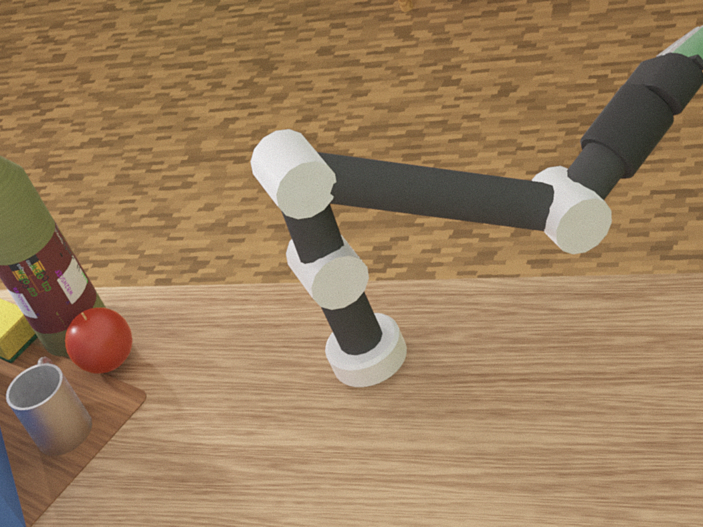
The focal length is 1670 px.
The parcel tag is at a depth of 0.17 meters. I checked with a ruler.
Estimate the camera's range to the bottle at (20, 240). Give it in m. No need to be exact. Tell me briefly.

That's 1.9 meters.

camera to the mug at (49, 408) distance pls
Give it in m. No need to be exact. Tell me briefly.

About 1.8 meters.

